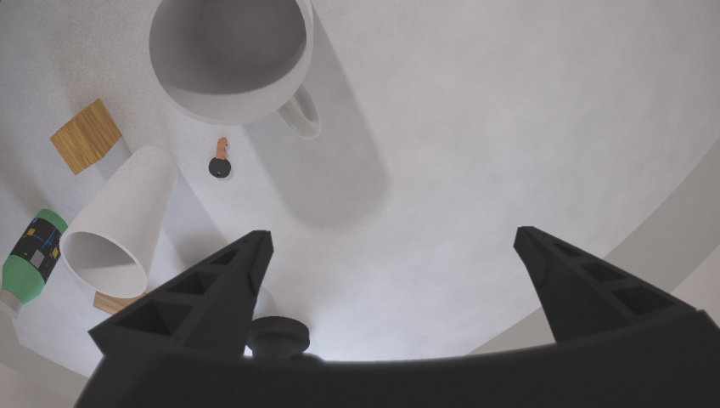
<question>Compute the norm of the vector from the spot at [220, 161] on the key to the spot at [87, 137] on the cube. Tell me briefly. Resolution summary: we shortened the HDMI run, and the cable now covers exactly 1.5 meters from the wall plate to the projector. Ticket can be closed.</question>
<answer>roughly 0.112 meters</answer>
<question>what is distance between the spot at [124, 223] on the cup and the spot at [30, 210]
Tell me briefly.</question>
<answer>About 0.248 meters, straight-line.</answer>
